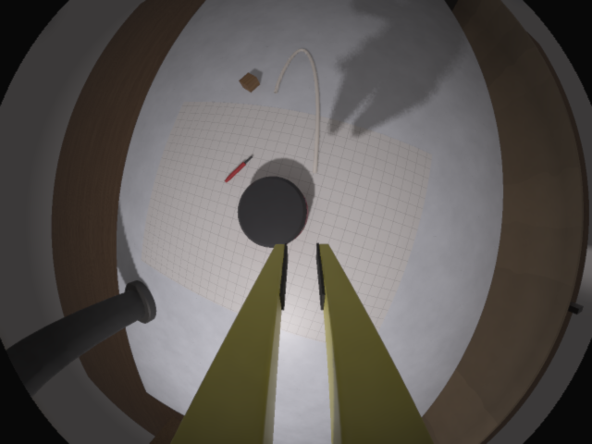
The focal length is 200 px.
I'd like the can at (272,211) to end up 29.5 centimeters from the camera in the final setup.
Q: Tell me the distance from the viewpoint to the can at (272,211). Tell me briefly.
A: The can at (272,211) is at a depth of 22.5 centimeters.
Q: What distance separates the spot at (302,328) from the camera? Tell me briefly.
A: The camera depth at the spot at (302,328) is 25.8 centimeters.
